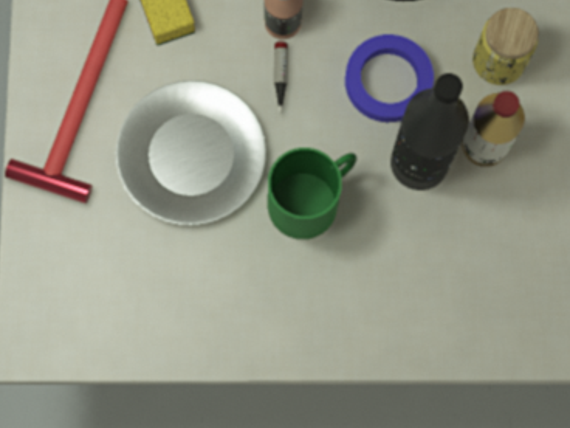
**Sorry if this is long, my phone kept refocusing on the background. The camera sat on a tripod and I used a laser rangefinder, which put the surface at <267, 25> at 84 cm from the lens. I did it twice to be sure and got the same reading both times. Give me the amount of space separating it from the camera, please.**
84 cm

